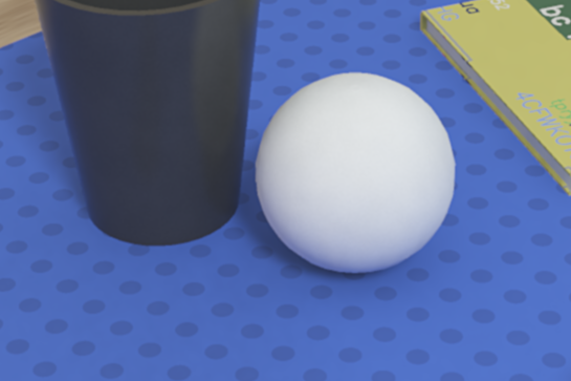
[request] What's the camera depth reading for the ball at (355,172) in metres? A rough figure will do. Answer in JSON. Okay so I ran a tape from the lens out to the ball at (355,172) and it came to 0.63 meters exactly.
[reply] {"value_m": 0.63}
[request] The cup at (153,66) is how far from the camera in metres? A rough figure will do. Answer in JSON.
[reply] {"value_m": 0.64}
